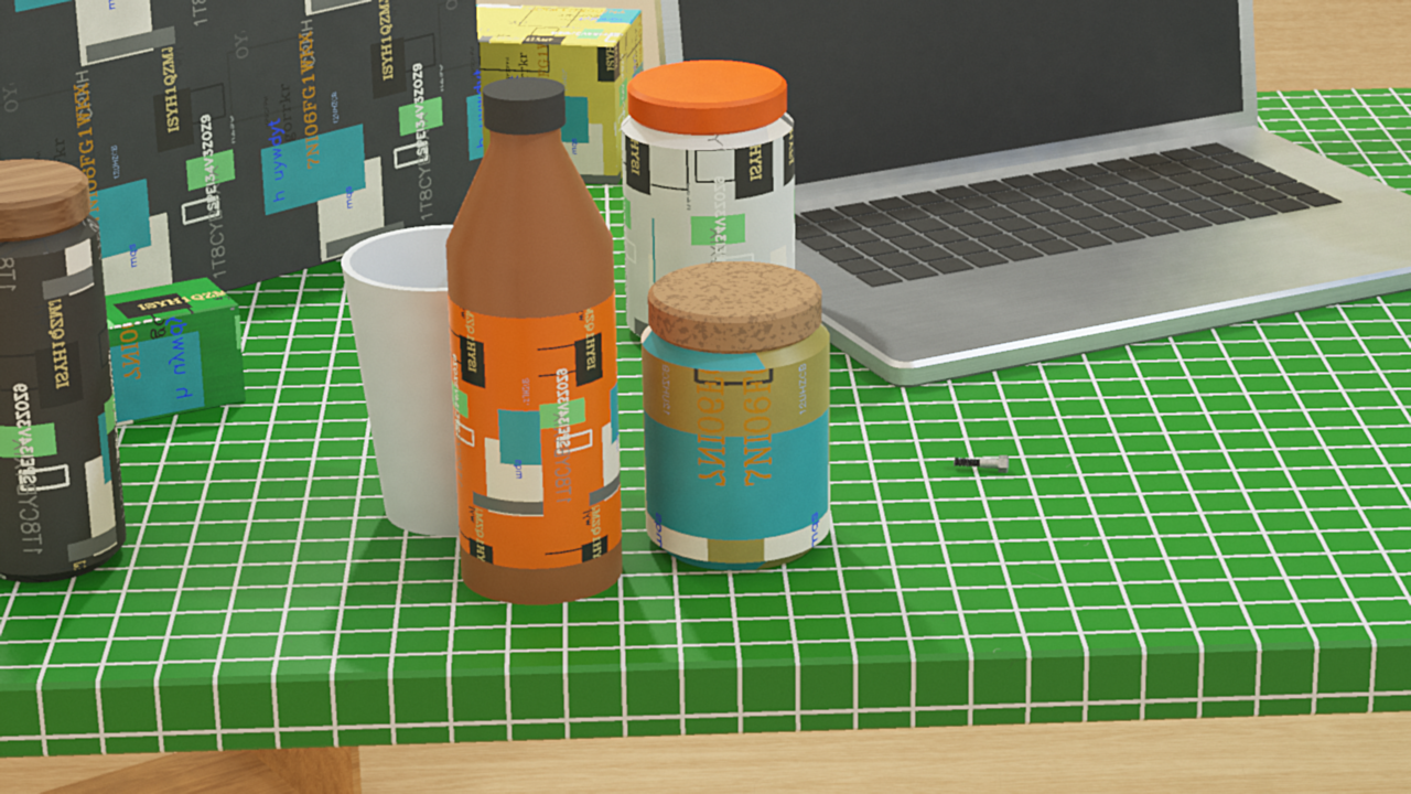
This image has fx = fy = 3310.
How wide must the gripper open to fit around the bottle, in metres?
0.06 m
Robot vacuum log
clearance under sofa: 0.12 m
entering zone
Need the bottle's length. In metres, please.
0.2 m
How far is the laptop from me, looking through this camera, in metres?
1.68 m
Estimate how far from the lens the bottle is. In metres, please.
1.21 m
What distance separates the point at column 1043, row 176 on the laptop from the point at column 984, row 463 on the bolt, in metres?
0.36 m
